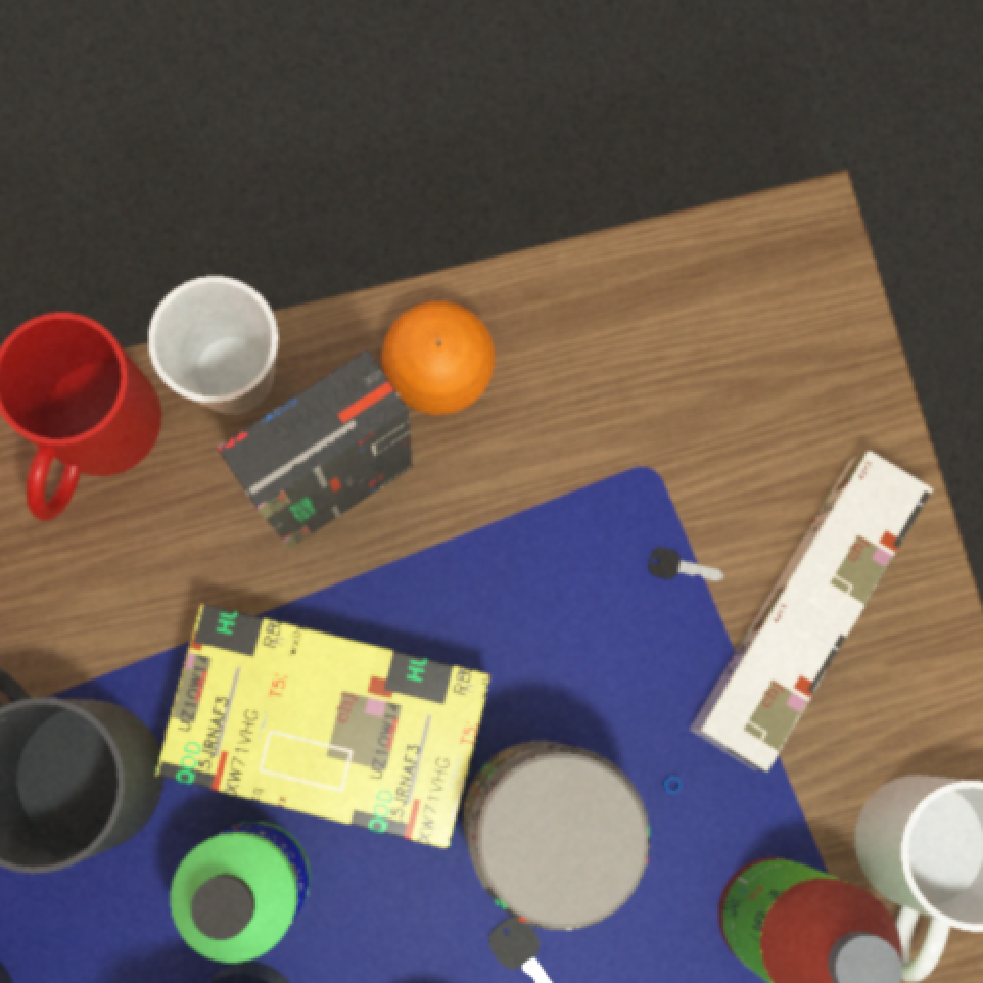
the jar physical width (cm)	9
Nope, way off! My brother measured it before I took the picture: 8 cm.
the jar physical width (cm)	8
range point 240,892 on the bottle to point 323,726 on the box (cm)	10
